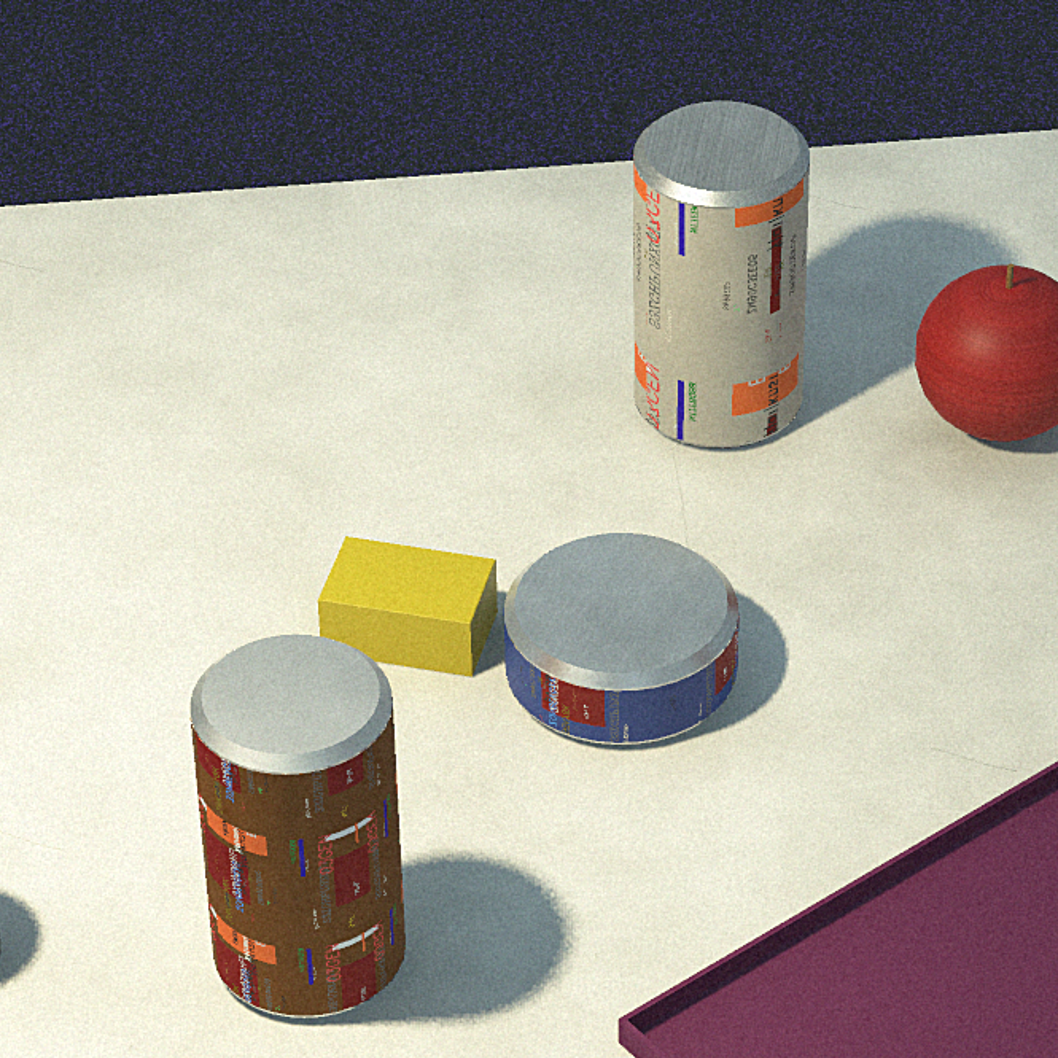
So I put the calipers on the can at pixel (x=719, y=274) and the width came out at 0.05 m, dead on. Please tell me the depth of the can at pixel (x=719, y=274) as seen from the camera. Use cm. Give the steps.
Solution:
Physical span: about 5.0 cm (given)
Endpoints: (634, 274), (805, 274)
Span in pixels = 805 - 634 = 171 px
Focal length: about 4460 px
Distance from the camera = focal length * physical span / span in pixels = 4460 * 5.0 / 171 = 130.4 cm
